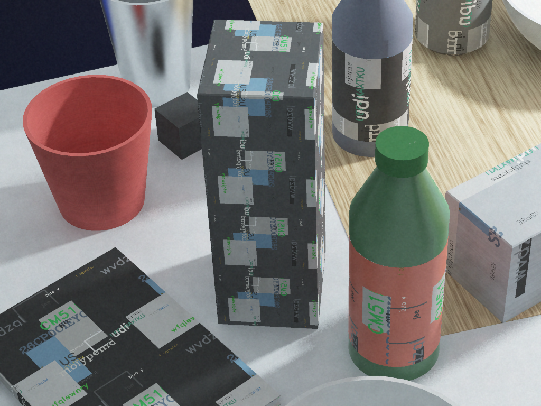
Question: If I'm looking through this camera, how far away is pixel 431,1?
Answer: 105.4 cm

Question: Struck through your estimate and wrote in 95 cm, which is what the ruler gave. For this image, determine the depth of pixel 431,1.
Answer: 95 cm

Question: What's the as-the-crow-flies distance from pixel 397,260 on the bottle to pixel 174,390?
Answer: 15.3 cm

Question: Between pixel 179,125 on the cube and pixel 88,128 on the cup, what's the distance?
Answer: 6.1 cm

